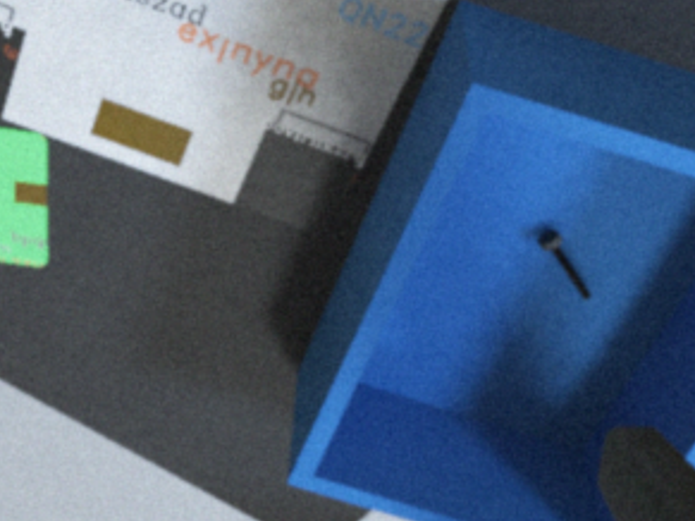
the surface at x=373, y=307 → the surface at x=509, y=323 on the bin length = 0.081 m
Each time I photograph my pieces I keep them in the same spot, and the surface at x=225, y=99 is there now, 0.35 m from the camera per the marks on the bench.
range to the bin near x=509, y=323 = 0.394 m
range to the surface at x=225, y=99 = 0.35 m
